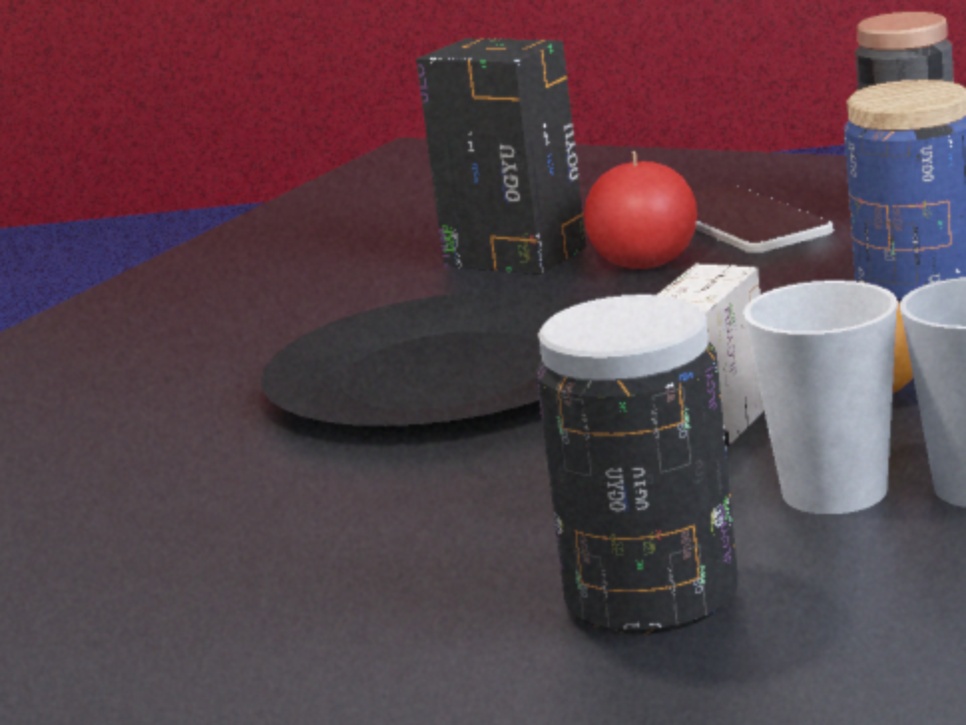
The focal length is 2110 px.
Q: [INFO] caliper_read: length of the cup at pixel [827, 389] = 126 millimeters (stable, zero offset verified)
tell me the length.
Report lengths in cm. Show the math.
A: True size ≈ 12.6 cm (given)
There's nothing to calculate: the length is 12.6 cm.
